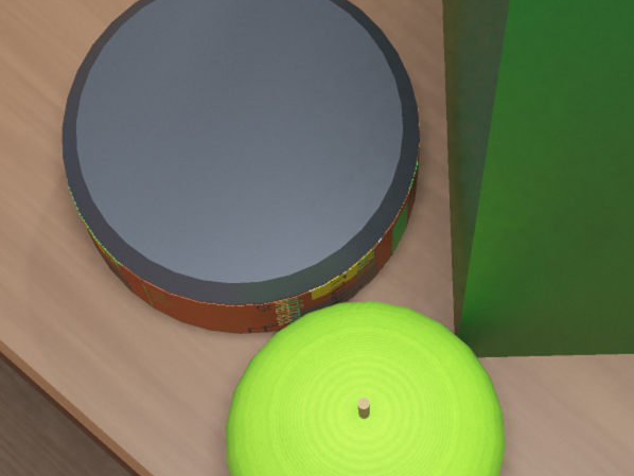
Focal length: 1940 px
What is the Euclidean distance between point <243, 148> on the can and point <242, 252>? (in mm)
approximately 25 mm

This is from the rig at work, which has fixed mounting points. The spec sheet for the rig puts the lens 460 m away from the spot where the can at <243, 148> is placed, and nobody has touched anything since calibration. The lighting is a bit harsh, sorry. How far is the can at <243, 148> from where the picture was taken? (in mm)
I think there's been a mix-up: it looks like 456 mm, not 460 m.

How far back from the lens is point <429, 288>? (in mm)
approximately 480 mm

